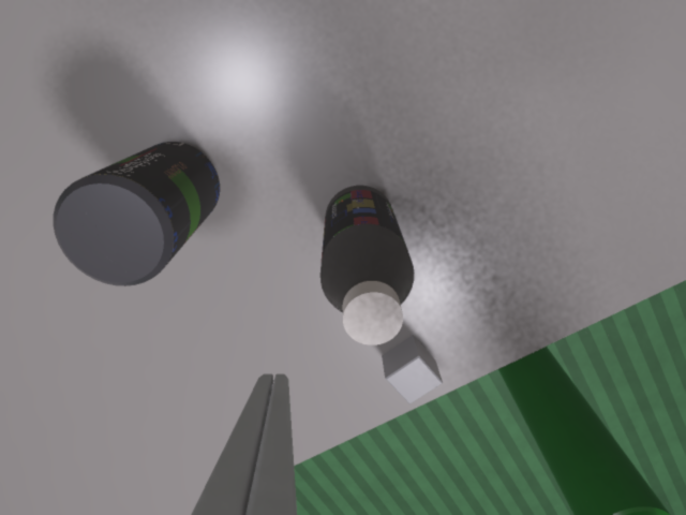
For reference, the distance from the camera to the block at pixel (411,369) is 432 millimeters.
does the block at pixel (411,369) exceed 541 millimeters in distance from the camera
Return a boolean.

false

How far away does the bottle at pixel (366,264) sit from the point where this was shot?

274 millimeters

